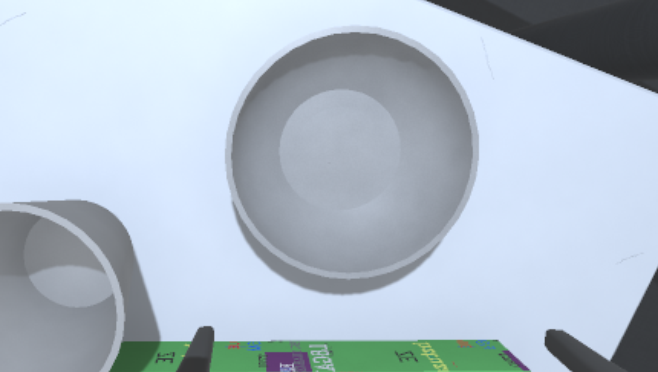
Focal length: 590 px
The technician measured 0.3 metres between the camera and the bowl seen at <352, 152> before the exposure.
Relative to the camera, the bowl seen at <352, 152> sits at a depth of 0.3 metres.
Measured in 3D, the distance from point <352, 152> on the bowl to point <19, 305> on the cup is 0.179 metres.
